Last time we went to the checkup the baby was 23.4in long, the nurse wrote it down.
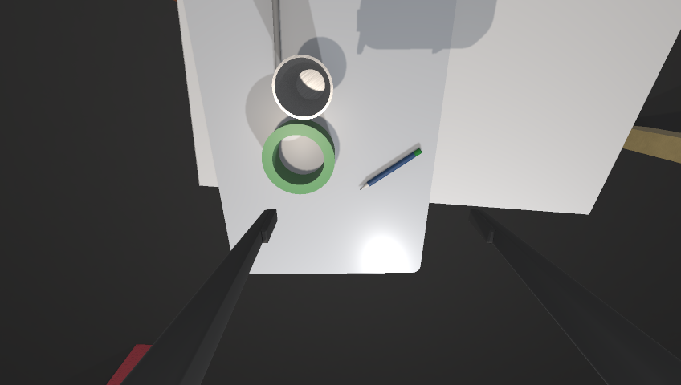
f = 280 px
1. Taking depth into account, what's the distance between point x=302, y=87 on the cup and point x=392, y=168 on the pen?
7.4in.
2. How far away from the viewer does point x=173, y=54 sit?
47.1in.
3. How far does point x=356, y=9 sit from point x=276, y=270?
18.1in.
